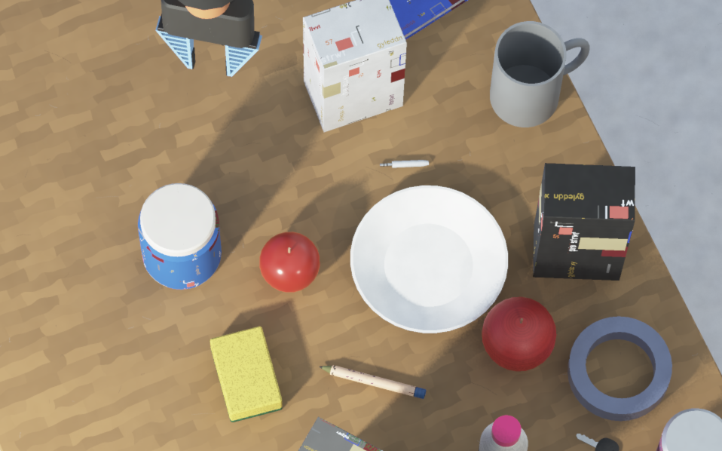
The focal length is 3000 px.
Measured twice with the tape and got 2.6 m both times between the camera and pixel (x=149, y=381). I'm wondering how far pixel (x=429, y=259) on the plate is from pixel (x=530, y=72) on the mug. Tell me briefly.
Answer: 0.2 m
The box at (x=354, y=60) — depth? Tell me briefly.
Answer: It's 2.57 m away.
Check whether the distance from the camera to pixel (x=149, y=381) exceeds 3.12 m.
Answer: no
